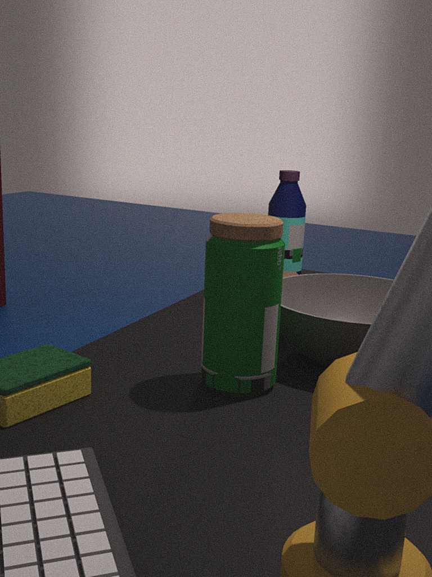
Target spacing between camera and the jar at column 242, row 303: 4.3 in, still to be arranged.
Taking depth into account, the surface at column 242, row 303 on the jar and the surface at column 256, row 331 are 1.1 in apart.
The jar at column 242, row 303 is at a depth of 22.5 in.
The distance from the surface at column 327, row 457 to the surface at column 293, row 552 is 2.9 in.
